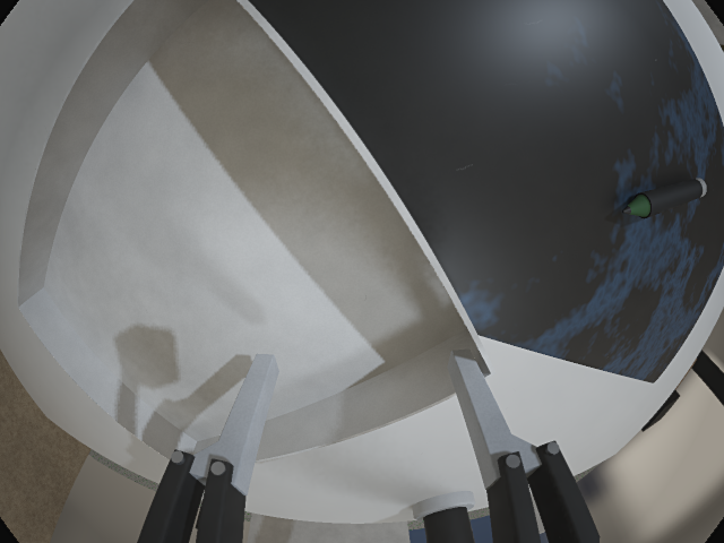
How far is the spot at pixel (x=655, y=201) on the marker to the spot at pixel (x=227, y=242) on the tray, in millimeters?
about 226 mm
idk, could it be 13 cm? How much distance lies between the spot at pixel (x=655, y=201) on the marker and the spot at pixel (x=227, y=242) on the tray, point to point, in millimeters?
about 226 mm
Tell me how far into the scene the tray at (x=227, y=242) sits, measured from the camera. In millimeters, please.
about 104 mm
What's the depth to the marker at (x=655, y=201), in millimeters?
about 86 mm
